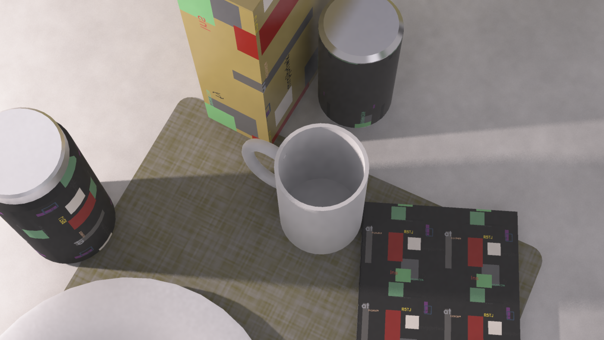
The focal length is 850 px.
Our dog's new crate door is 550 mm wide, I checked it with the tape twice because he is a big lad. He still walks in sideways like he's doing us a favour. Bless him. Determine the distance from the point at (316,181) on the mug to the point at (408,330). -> 149 mm
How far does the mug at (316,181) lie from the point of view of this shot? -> 726 mm
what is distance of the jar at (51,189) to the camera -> 581 mm
